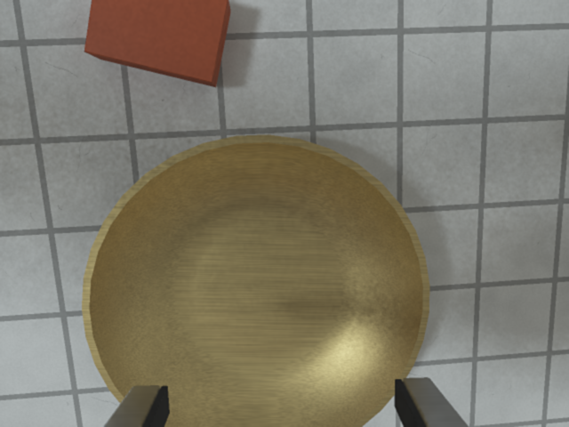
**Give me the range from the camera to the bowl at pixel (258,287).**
roughly 20.4 cm

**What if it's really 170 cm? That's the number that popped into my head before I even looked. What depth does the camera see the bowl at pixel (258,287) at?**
roughly 20.4 cm

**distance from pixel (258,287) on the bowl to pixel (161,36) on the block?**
roughly 11.5 cm

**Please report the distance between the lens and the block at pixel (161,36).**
roughly 16.6 cm

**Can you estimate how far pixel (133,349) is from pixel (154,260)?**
roughly 4 cm

